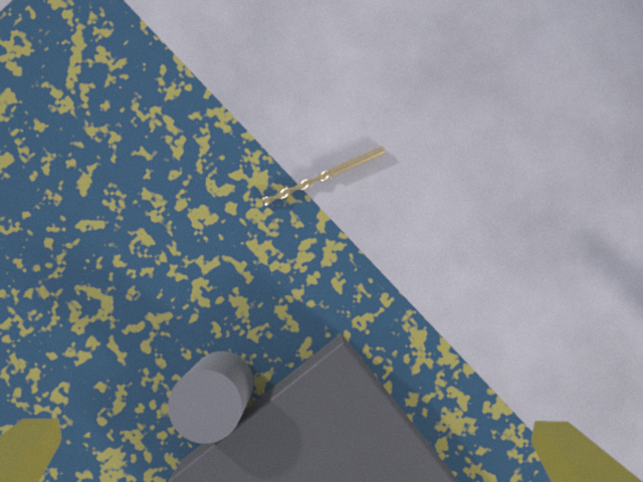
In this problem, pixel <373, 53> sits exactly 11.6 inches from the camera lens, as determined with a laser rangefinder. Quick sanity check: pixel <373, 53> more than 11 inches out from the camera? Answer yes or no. Yes.
